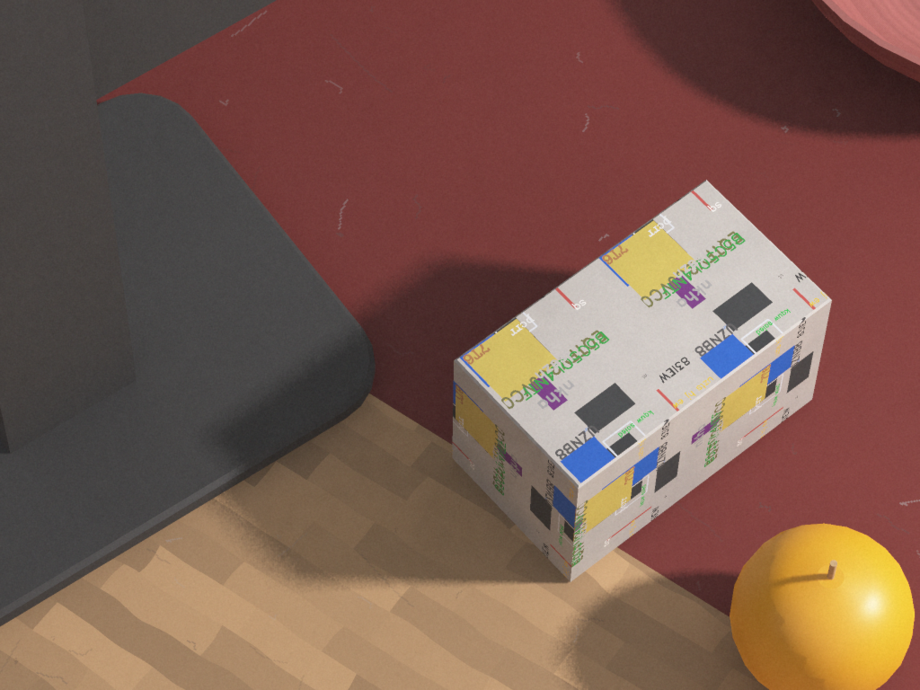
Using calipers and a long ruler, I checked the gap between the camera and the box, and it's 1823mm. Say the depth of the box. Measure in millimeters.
I'll go with the given 1823mm.
